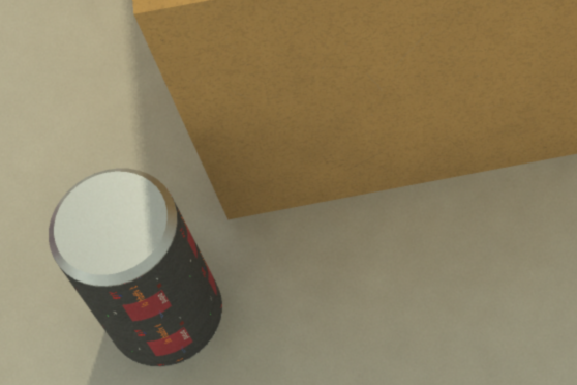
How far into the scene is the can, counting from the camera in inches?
30.3 inches
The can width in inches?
2.5 inches
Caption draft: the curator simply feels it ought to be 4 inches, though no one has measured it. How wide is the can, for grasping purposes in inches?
2.5 inches
